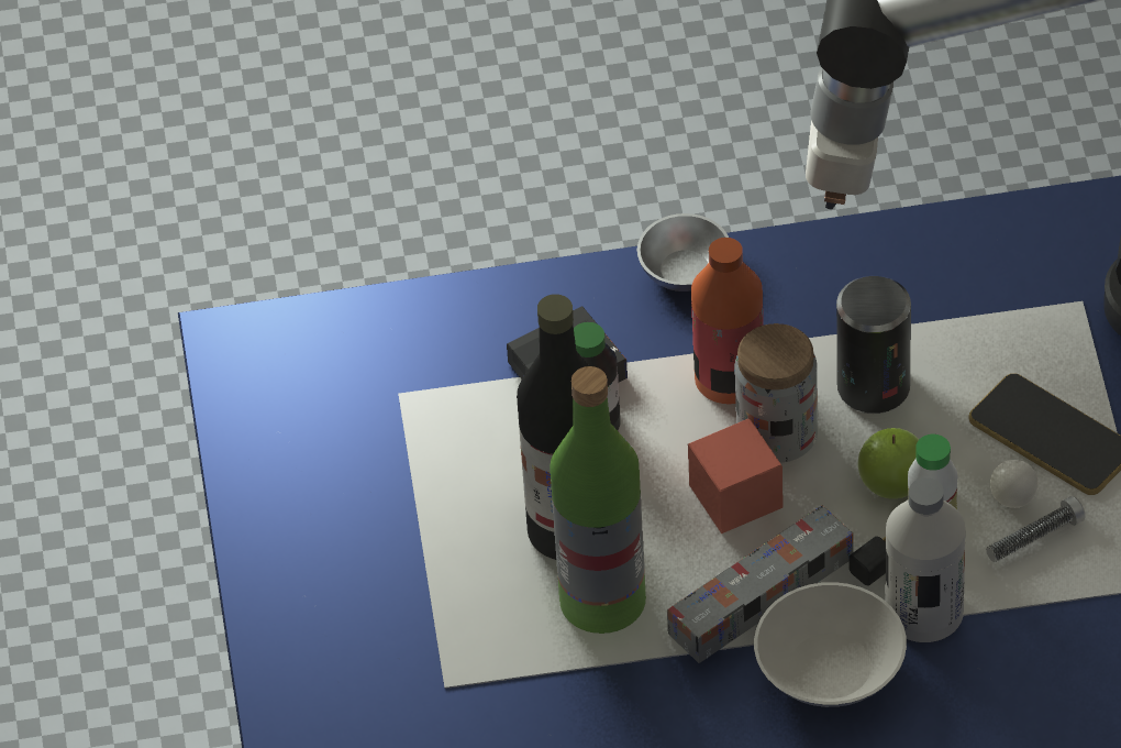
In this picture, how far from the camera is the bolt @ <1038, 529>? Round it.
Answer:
around 4.8 meters
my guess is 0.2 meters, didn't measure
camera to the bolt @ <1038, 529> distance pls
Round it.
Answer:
around 4.8 meters
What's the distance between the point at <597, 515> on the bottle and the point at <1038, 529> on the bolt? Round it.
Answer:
around 0.4 meters
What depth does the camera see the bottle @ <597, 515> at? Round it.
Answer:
around 4.7 meters
